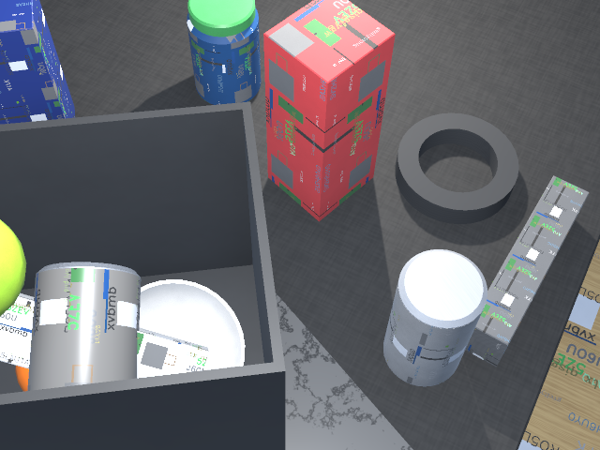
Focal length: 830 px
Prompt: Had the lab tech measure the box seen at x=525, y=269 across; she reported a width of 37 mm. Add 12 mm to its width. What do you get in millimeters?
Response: 49 mm

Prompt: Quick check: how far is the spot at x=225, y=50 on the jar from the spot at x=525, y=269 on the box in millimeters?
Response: about 361 mm

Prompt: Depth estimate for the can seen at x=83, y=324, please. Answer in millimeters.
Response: about 595 mm

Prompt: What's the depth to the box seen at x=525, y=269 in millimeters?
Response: about 754 mm

